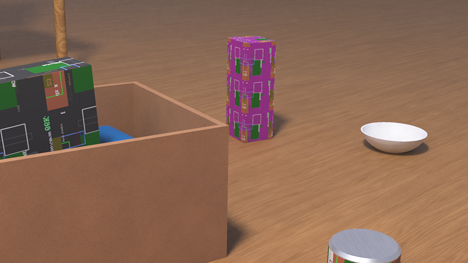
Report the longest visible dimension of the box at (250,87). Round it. 20 cm
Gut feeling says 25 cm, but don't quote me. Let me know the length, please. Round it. 20 cm
